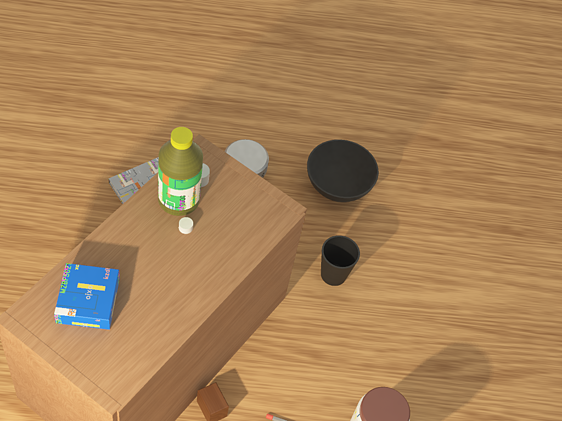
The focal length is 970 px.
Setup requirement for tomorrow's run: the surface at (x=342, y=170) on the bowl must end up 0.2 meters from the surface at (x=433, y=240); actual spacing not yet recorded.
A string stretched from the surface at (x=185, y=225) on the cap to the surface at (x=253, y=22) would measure 0.77 meters.
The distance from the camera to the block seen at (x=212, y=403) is 1.53 meters.
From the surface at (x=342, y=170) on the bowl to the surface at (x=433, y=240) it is 0.22 meters.
